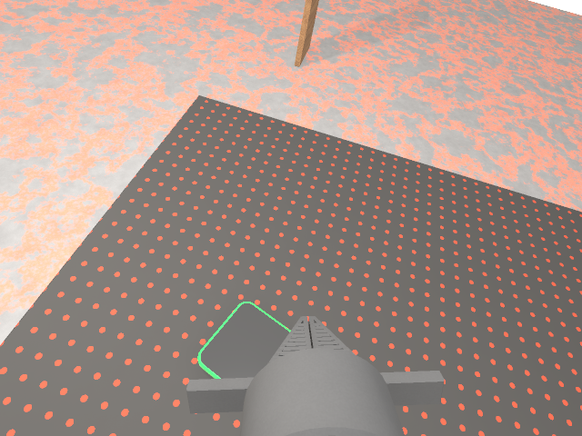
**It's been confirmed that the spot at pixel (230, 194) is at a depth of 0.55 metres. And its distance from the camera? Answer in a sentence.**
The depth is 0.55 metres.

